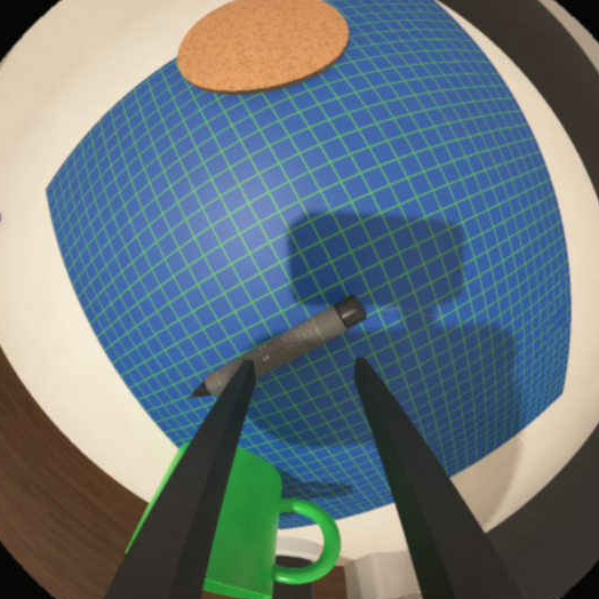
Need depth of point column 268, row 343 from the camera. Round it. 0.1 m
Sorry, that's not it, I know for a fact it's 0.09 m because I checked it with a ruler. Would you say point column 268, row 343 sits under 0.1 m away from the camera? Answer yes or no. yes
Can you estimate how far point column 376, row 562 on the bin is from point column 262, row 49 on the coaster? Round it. 0.43 m
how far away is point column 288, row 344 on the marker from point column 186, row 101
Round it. 0.11 m
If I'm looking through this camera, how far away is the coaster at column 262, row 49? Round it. 0.06 m
